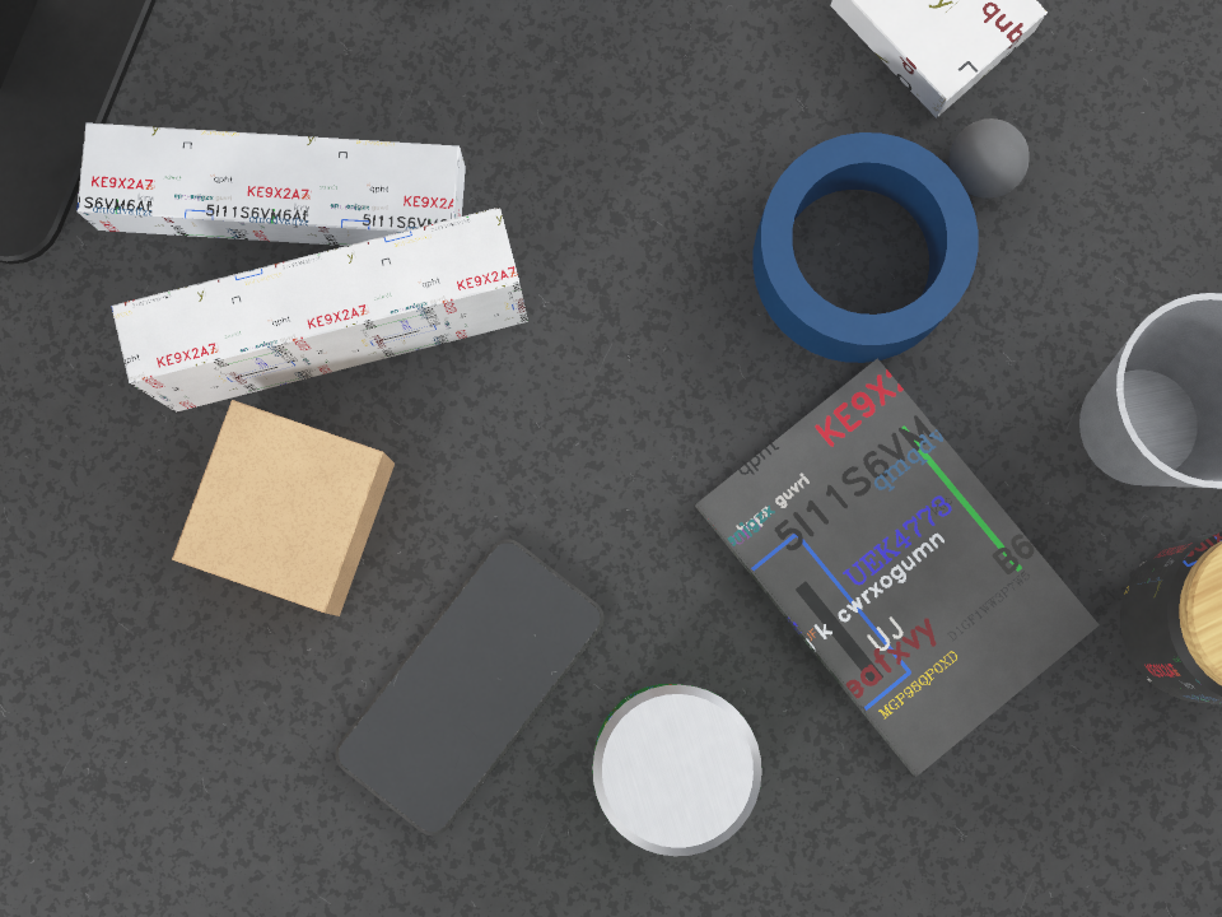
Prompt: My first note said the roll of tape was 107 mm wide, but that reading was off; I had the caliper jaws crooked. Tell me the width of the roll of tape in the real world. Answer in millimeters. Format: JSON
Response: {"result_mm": 114}

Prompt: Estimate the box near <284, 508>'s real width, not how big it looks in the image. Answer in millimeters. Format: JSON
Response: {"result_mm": 84}

